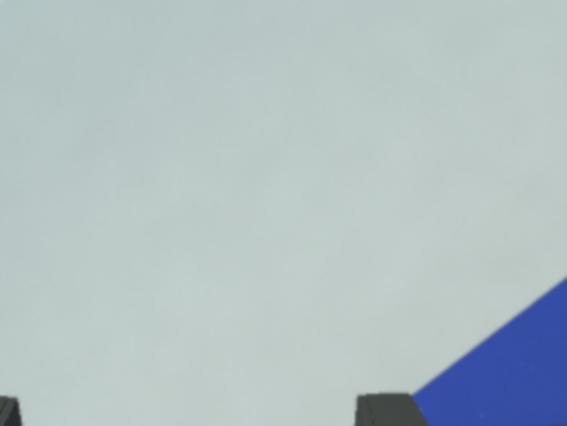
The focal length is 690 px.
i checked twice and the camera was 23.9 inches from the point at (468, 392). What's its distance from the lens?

23.9 inches.

